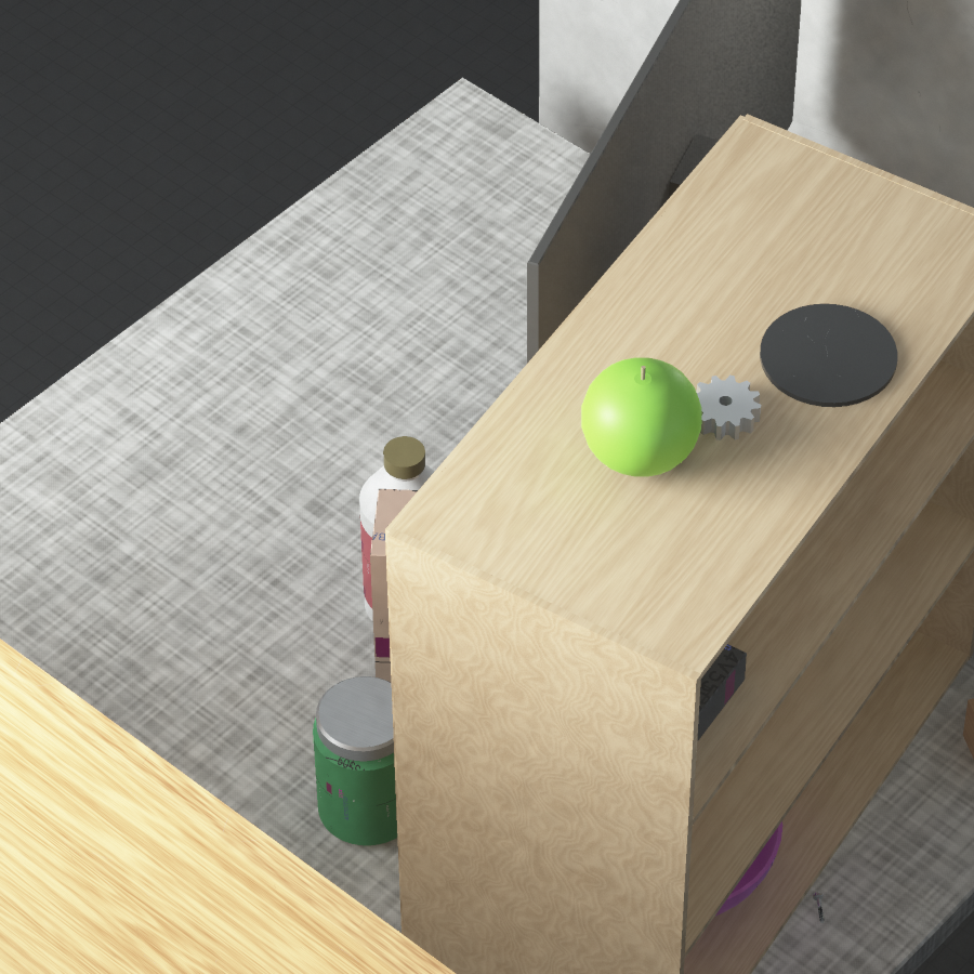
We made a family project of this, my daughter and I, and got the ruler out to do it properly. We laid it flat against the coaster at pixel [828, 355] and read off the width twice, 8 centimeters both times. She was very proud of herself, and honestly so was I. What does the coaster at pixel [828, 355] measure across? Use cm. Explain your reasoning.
Physical span ≈ 8.0 cm, as given
So the width is 8.0 cm.
